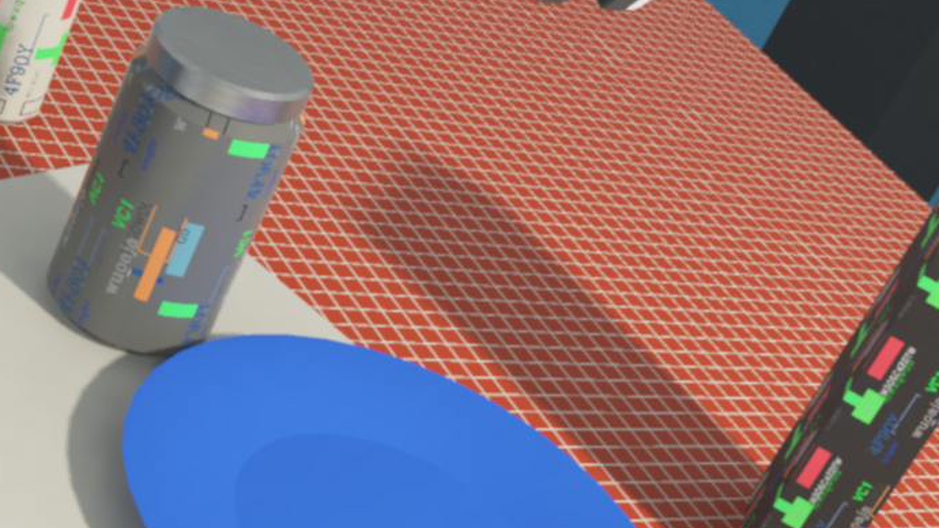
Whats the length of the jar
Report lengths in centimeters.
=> 14.8 cm
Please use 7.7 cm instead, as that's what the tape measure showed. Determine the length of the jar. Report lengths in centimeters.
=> 7.7 cm
